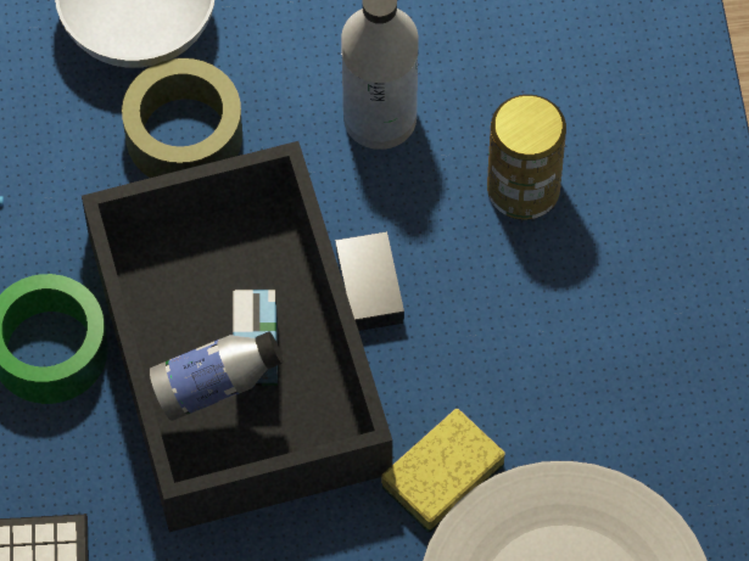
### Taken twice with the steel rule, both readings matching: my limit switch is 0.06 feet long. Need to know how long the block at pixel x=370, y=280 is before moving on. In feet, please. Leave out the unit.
0.3

